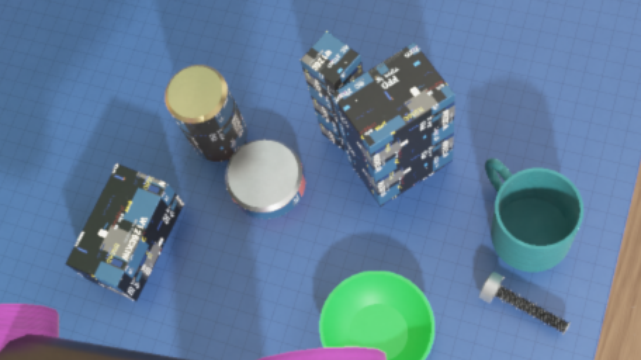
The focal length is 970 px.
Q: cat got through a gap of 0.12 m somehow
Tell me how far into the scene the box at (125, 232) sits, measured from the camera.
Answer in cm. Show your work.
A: Real size ≈ 8.5 cm
Edges: (91, 213), (160, 248)
Size in the image = √((160 - 91)² + (248 - 213)²) = 77 px
Distance from the camera = focal length · real size / size in the image = 970 · 8.5 / 77 = 107.1 cm
